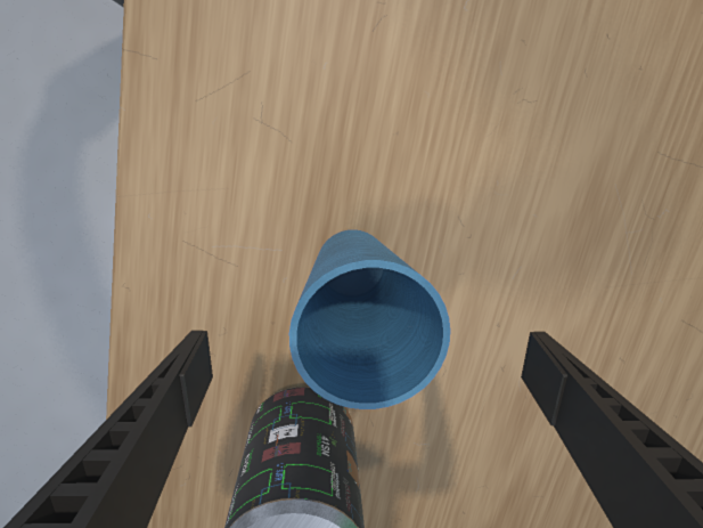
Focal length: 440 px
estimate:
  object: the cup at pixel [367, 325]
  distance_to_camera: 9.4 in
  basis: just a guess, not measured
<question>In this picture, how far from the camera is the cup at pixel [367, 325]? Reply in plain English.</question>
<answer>Along the camera's viewing axis, the cup at pixel [367, 325] is 9.9 in out.</answer>
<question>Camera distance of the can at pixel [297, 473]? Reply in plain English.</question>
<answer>The range from the camera to the can at pixel [297, 473] is 8.9 in.</answer>
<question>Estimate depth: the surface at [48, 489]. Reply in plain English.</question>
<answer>Relative to the camera, the surface at [48, 489] sits at a depth of 3 in.</answer>
